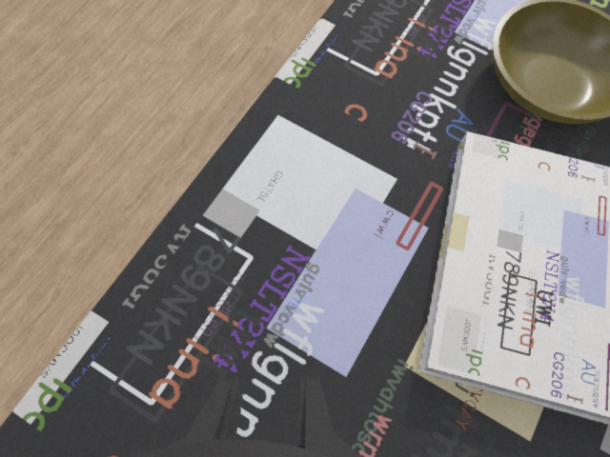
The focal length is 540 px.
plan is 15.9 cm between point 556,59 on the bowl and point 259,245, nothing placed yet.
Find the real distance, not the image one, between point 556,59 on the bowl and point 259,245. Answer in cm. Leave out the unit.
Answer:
20.3
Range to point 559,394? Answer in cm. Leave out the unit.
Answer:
22.6
